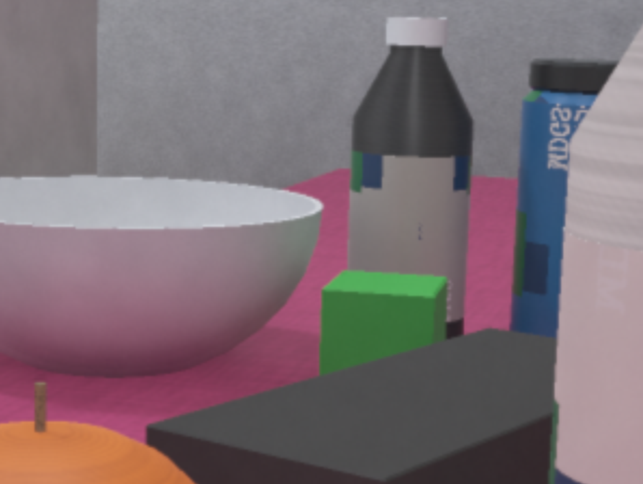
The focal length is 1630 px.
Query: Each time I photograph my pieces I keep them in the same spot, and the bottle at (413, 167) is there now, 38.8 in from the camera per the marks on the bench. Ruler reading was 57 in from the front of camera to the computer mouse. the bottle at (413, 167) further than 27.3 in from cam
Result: Yes.
